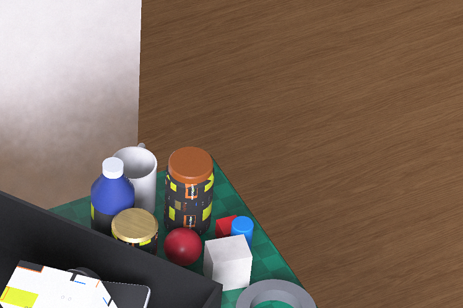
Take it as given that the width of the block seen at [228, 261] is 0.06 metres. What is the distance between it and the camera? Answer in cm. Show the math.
Actual span = 6.0 cm (as stated)
Edges: (203, 267), (251, 259)
Span in the image = √((251 - 203)² + (267 - 259)²) = 49 px
Focal length ≈ 1520 px
Distance = focal length · actual span / span in the image = 1520 · 6.0 / 49 = 186.1 cm
